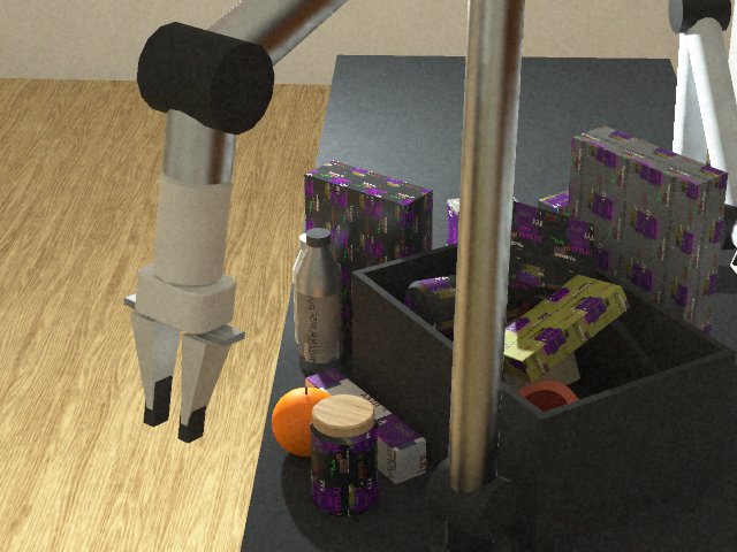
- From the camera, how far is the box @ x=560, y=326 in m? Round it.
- About 1.7 m.
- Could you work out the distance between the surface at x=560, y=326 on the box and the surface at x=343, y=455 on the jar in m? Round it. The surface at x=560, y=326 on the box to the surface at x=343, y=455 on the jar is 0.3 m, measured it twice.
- 0.3 m.
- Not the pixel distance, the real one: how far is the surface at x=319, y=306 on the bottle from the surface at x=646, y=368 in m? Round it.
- About 0.4 m.
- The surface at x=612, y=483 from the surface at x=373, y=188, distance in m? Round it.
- About 0.6 m.
